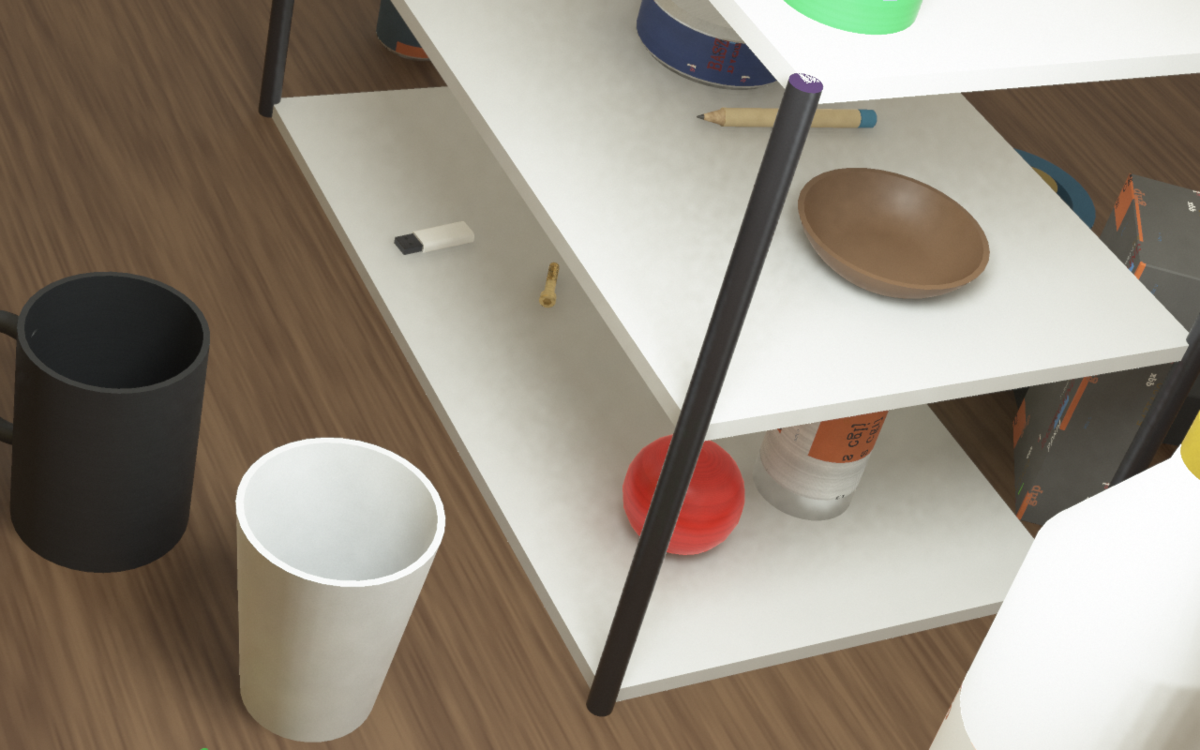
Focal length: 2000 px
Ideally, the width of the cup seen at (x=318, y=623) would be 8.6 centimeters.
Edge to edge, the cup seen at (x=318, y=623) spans 7.5 centimeters.
